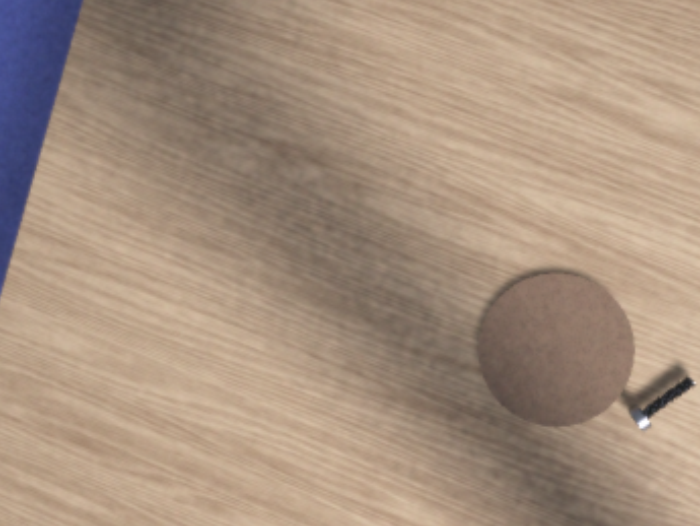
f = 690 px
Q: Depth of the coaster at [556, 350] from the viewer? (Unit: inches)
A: 14.4 inches
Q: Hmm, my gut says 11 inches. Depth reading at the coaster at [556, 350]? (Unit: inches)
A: 14.4 inches
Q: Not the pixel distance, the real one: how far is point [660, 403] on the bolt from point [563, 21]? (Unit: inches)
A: 8.4 inches
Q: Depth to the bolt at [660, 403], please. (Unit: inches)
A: 13.6 inches
